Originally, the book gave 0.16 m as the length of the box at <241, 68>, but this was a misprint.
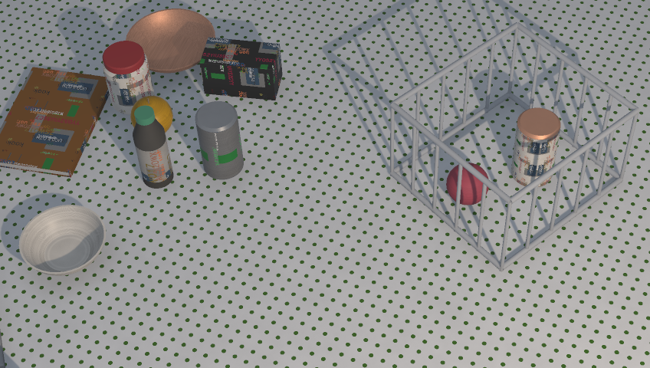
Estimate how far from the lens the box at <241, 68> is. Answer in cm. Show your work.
True size ≈ 14.0 cm
Edges: (200, 65), (281, 72)
Size in the image = sqrt((281 - 200)^2 + (72 - 65)^2) = 81 px
Focal length ≈ 1210 px
Distance from the camera = focal length * true size / size in the image = 1210 * 14.0 / 81 = 209.1 cm
